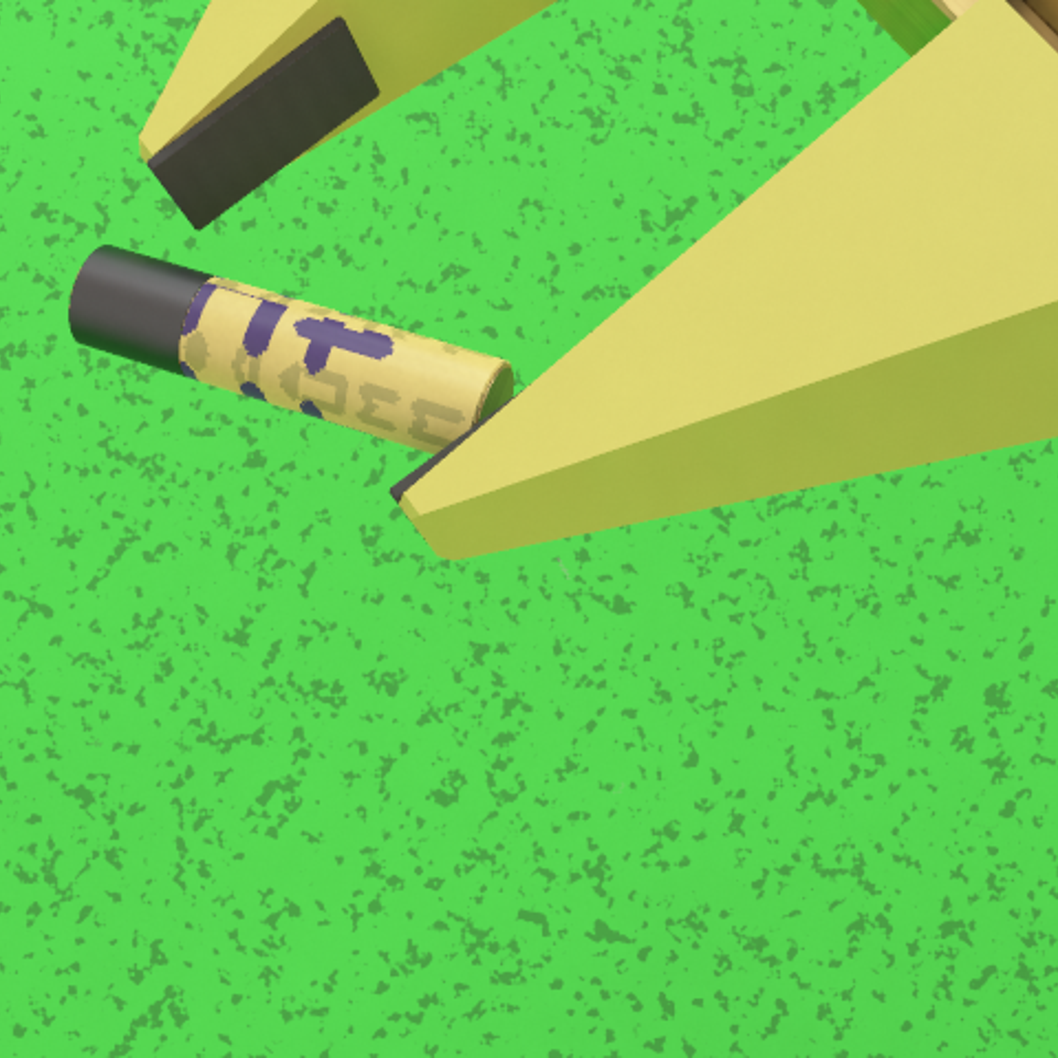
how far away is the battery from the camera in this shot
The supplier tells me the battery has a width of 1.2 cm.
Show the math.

Actual size = 1.2 cm (your figure)
Endpoints: (273, 405), (303, 303)
Apparent size = sqrt((303 - 273)^2 + (405 - 303)^2) = 106 px
Focal length: about 2270 px
Distance from the camera = focal length * actual size / apparent size = 2270 * 1.2 / 106 = 25.7 cm
